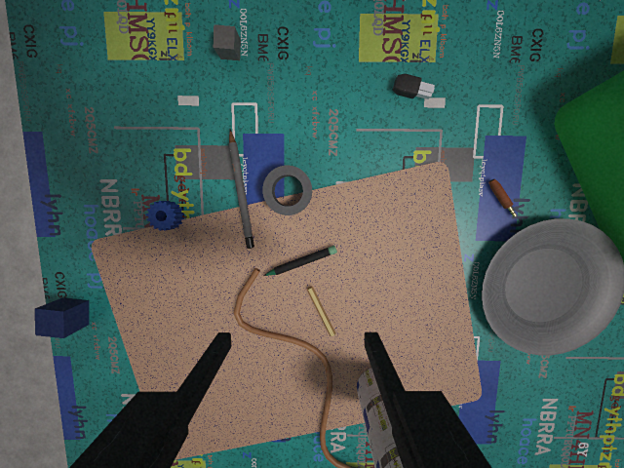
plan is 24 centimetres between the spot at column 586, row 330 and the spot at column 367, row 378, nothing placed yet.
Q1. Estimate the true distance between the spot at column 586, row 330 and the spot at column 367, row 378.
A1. About 25.5 centimetres apart.

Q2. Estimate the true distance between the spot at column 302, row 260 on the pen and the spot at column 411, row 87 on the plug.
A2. 21 centimetres

